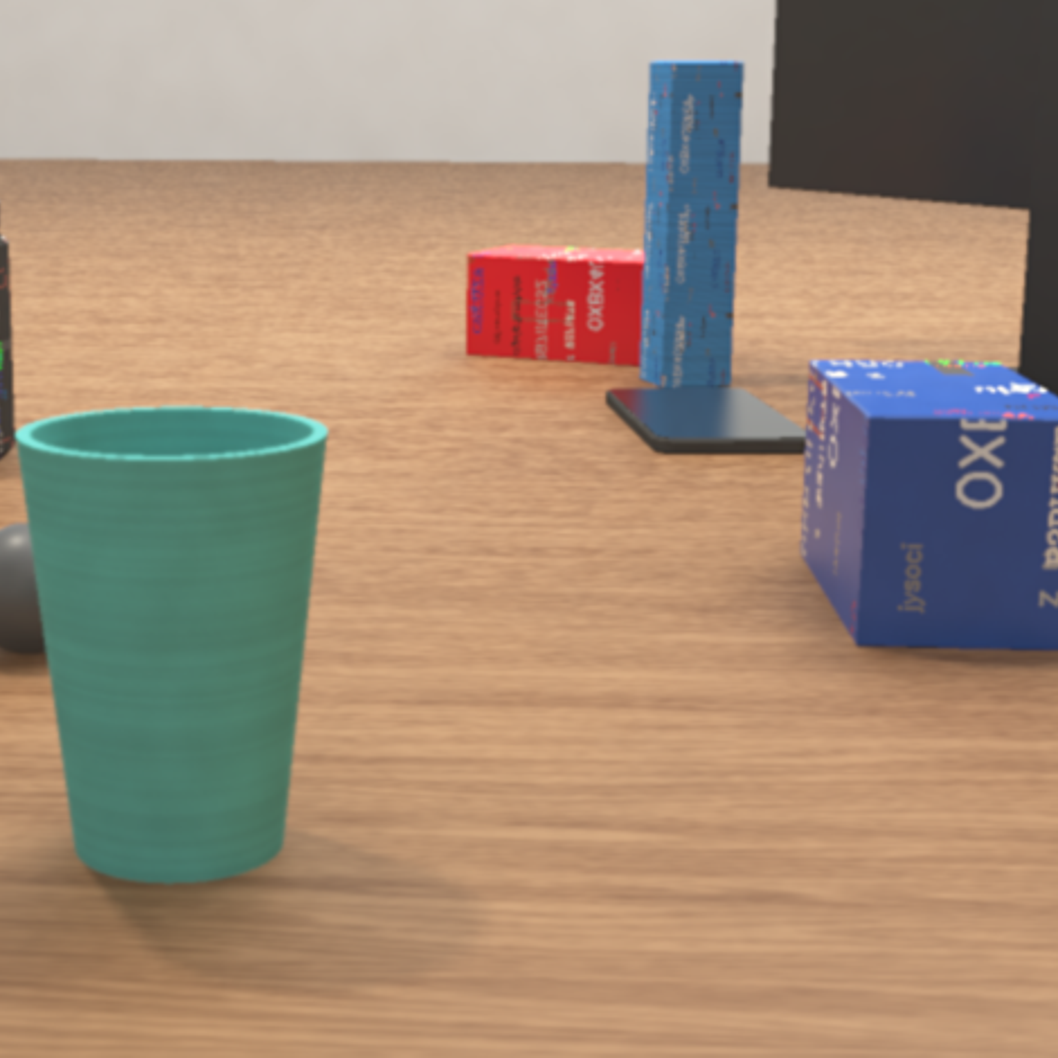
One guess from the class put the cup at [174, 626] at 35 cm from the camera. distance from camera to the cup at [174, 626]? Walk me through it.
Actual size: about 5.6 cm
Endpoints: (46, 644), (305, 644)
Apparent size = 305 - 46 = 259 px
Focal length: about 2040 px
Distance = focal length * actual size / apparent size = 2040 * 5.6 / 259 = 44.1 cm
